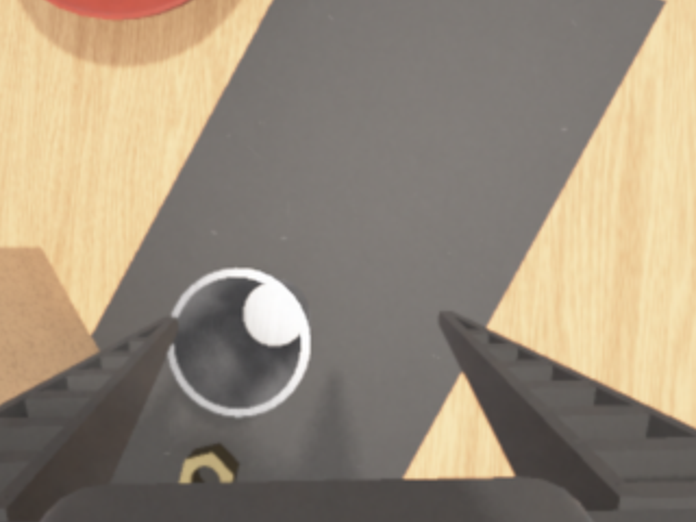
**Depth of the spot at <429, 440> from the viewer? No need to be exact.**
About 31 centimetres

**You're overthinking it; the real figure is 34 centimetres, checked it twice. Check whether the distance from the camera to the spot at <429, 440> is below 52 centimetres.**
Yes

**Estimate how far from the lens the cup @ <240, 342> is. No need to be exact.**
About 31 centimetres

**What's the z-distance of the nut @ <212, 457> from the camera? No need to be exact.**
About 32 centimetres

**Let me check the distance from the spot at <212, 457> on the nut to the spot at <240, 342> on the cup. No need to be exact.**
About 9 centimetres

